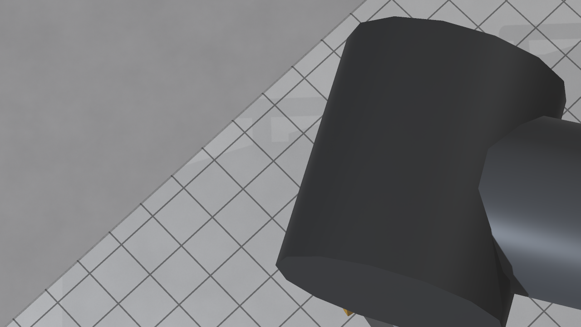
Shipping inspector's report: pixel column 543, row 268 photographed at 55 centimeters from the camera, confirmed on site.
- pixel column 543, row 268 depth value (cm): 55
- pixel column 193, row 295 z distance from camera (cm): 113.9
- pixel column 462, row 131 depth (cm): 55.2
